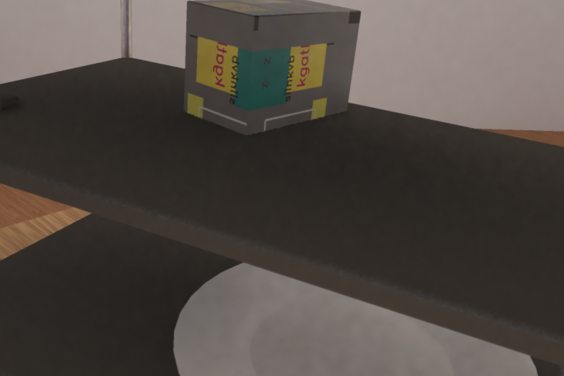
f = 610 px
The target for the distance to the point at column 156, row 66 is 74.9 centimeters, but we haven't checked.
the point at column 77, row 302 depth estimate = 47.5 centimeters.
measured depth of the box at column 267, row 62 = 40.7 centimeters.
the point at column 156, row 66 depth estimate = 58.1 centimeters.
